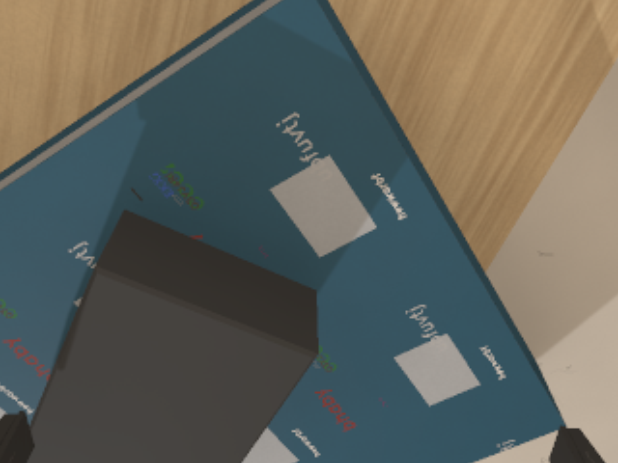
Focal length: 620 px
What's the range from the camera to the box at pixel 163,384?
The box at pixel 163,384 is at a depth of 12 cm.

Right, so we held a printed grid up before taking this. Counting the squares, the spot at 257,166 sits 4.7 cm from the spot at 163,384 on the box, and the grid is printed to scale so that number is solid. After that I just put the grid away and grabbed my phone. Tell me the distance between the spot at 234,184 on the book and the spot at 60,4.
A string stretched from the spot at 234,184 on the book to the spot at 60,4 would measure 5.4 cm.

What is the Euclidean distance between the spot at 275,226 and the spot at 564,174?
The distance from the spot at 275,226 to the spot at 564,174 is 7.5 cm.

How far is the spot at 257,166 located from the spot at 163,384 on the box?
As the crow flies, the spot at 163,384 on the box to the spot at 257,166 is 4.7 cm.

